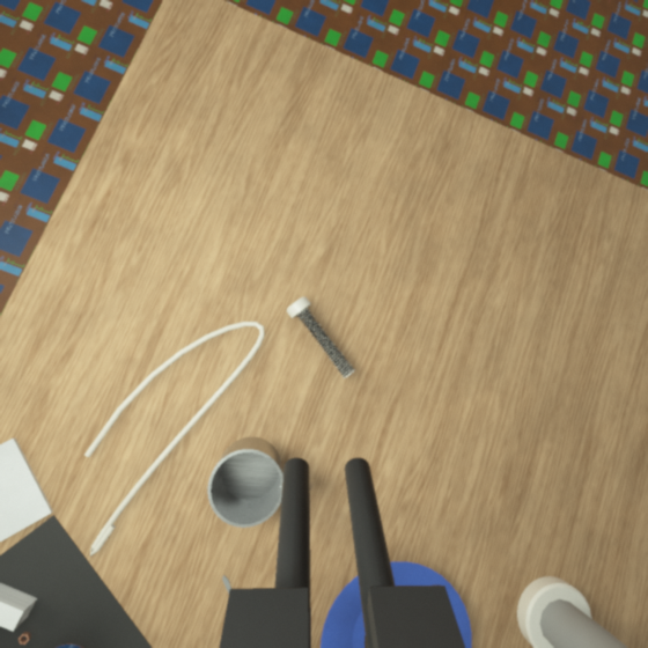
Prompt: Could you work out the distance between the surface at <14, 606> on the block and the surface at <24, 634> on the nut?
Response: Around 1.7 inches

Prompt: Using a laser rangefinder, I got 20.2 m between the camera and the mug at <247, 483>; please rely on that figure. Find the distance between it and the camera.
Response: Roughly 20.2 inches. The 20.2 m figure must have the wrong number or unit.

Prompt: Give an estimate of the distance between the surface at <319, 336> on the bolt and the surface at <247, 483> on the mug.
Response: Around 7.9 inches

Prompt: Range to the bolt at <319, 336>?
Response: Around 20.7 inches

